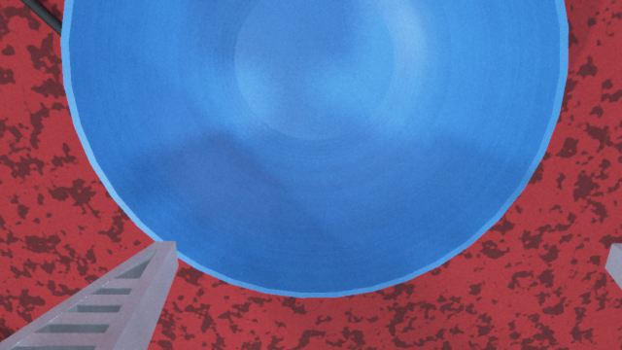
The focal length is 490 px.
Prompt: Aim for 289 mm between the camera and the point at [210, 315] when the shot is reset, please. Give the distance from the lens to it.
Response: Around 323 mm.

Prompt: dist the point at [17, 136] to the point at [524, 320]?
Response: Around 328 mm.

